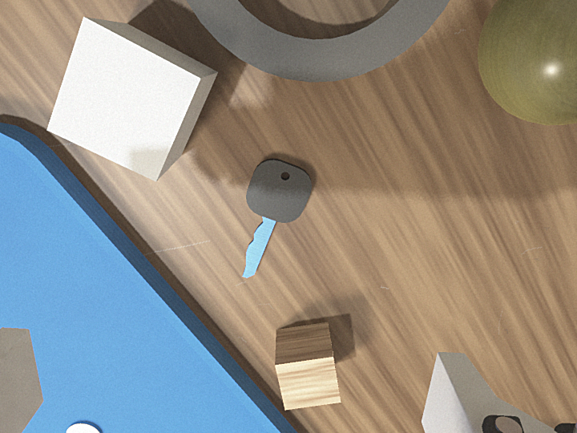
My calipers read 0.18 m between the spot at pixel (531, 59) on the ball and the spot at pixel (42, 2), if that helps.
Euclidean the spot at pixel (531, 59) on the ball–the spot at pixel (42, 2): 0.18 m.
